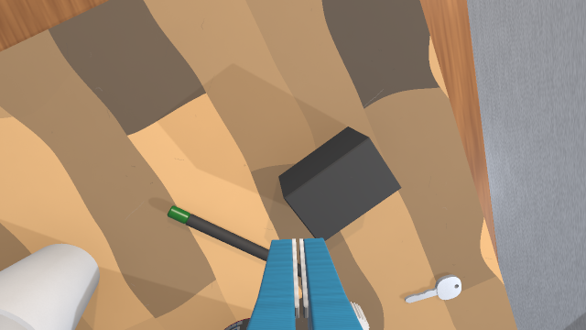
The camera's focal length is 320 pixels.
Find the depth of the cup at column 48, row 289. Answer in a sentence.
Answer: The distance from the camera to the cup at column 48, row 289 is 18.8 cm.
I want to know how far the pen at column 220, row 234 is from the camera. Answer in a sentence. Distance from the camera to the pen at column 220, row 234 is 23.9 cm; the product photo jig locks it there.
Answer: The depth of the pen at column 220, row 234 is 23.9 cm.
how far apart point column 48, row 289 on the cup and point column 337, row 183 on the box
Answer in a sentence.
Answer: The Euclidean distance from point column 48, row 289 on the cup to point column 337, row 183 on the box measures 18 cm.
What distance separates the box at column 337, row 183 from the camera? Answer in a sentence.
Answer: The distance from the camera to the box at column 337, row 183 is 19.7 cm.
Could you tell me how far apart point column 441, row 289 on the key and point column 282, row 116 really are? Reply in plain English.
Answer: Straight-line distance, point column 441, row 289 on the key to point column 282, row 116: 20.3 cm.
